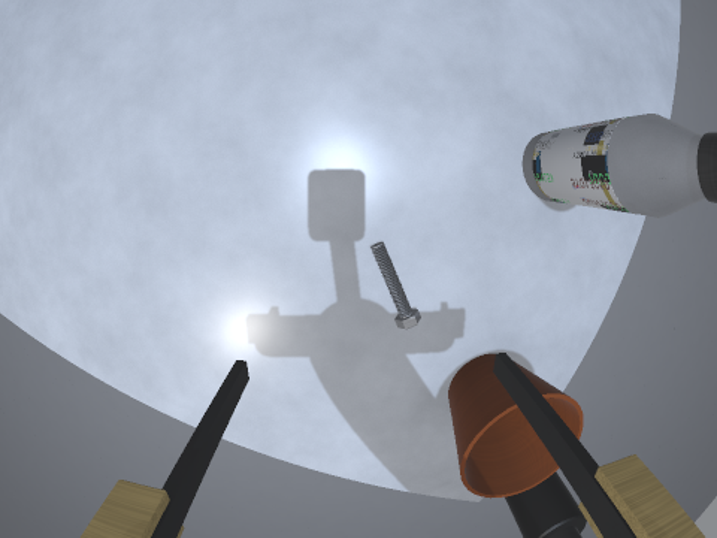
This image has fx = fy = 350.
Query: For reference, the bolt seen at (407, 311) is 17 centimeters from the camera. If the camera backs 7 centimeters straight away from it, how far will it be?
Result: 24 centimeters
